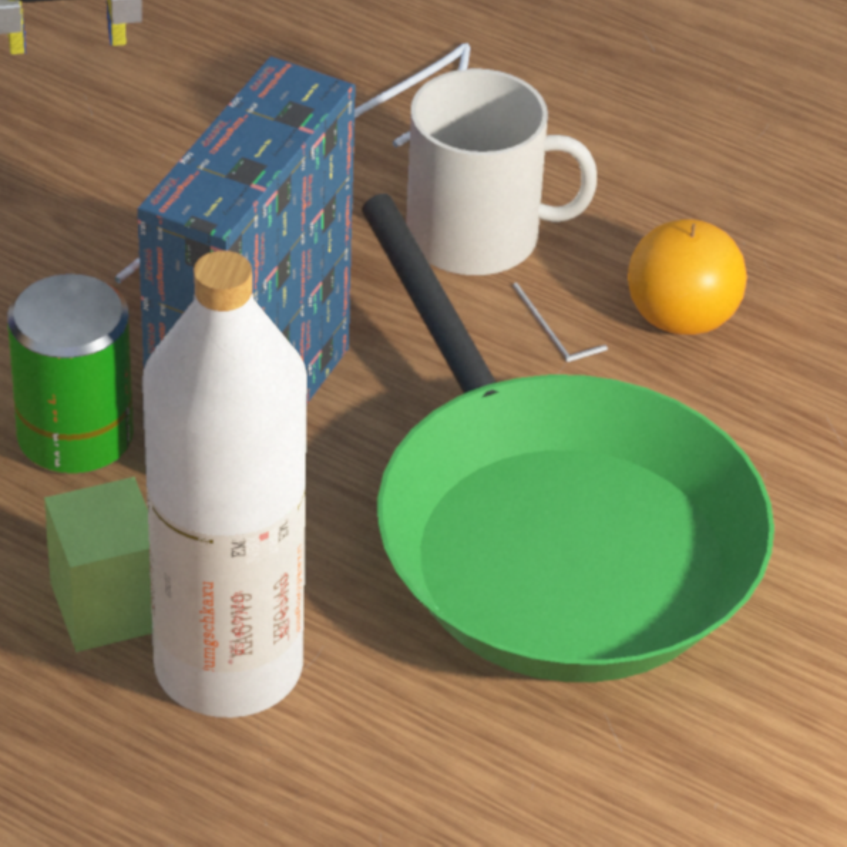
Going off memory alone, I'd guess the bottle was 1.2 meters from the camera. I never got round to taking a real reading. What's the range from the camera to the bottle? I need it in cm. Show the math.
Actual size ≈ 8.6 cm
Endpoints: (147, 484), (303, 484)
Apparent size = 303 - 147 = 156 px
Focal length ≈ 2990 px
Depth = focal length * actual size / apparent size = 2990 * 8.6 / 156 = 164.8 cm
